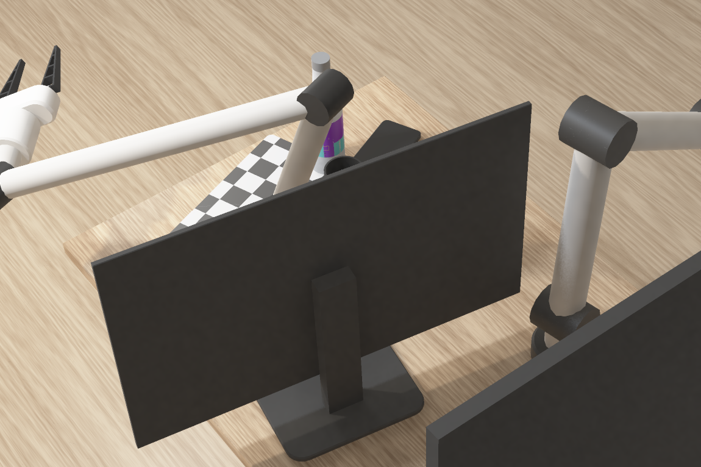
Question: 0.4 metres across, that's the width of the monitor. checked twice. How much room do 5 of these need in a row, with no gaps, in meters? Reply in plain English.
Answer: Going by the figure you gave, it's 2 metres.

